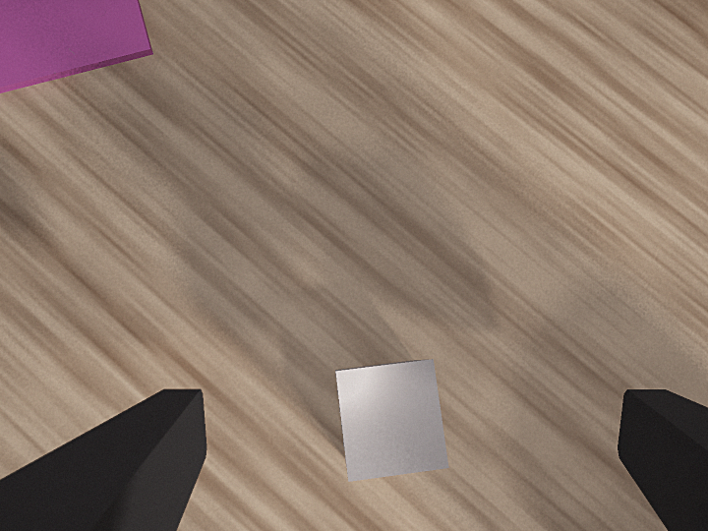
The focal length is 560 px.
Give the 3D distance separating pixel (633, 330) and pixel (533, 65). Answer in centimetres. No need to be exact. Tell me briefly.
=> Around 8 cm.
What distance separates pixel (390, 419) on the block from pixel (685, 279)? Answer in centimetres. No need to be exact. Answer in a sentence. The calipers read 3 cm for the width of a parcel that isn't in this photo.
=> My estimate is 10 cm.
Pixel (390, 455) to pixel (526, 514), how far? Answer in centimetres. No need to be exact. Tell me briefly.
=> Roughly 5 cm in a straight line.
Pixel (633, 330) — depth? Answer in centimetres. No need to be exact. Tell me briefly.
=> About 15 cm from the camera.
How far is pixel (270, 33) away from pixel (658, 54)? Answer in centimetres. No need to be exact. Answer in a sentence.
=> It's about 11 cm.
